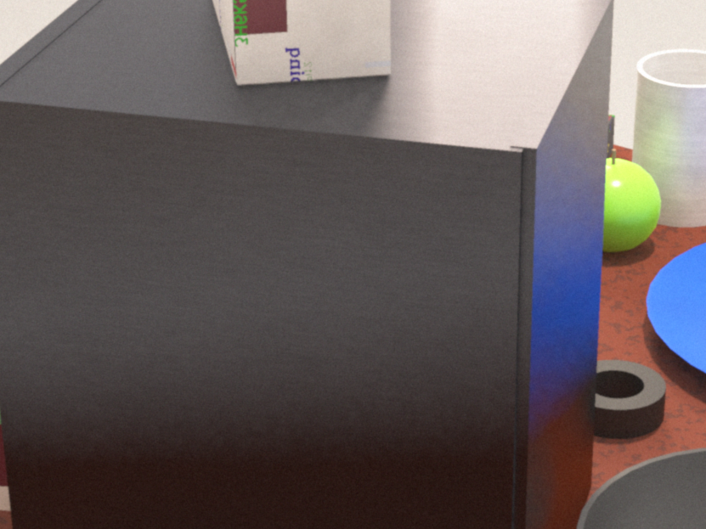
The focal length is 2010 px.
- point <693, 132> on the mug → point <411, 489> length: 20.9 inches
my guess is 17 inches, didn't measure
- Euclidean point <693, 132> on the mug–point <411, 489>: 20.9 inches
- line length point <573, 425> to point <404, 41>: 8.4 inches
